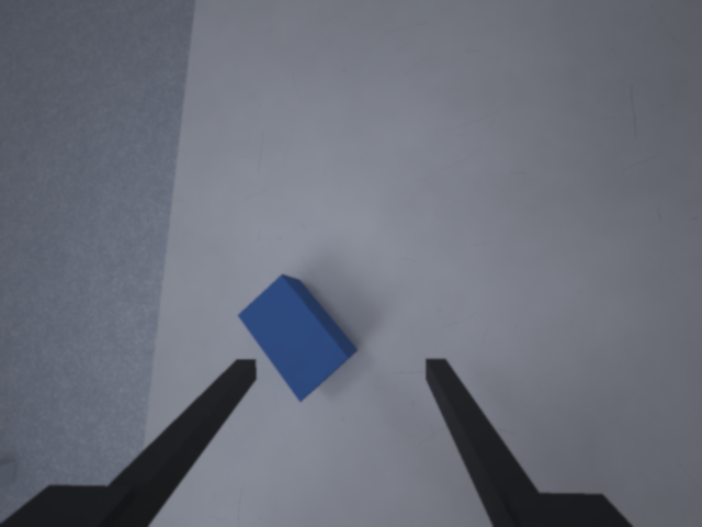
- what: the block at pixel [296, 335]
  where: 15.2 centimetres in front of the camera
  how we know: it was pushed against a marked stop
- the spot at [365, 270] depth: 18.1 centimetres
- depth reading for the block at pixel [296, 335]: 15.2 centimetres
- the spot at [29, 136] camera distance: 118.8 centimetres
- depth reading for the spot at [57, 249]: 105.4 centimetres
